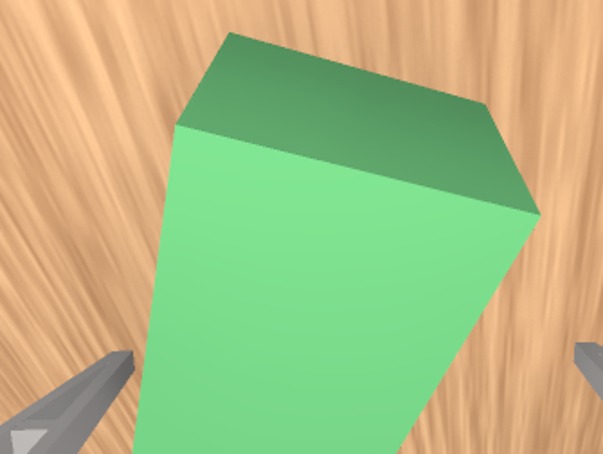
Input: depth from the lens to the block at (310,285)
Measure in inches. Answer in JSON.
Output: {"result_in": 3.2}
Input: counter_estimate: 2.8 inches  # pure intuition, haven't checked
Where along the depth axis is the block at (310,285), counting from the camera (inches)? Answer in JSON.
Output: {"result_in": 3.2}
